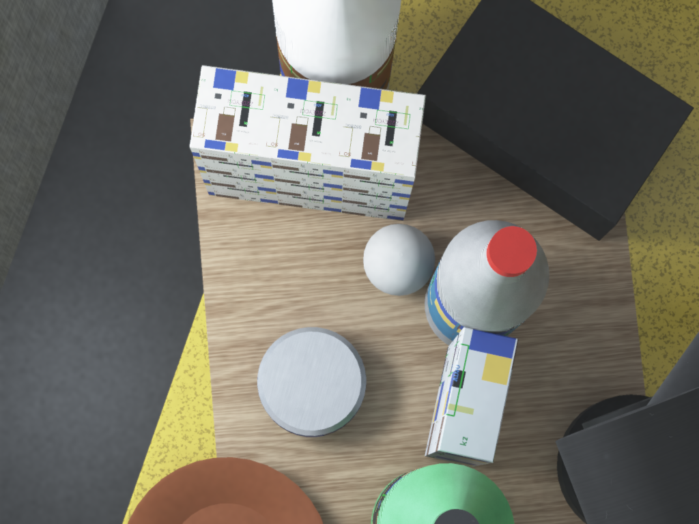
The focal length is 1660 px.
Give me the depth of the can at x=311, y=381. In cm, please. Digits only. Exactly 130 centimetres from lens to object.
130
